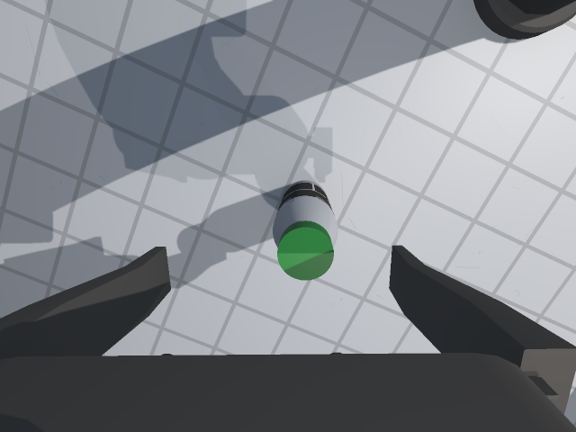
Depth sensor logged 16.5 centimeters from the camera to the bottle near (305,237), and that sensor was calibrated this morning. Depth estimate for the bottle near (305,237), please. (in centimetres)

16.5 cm

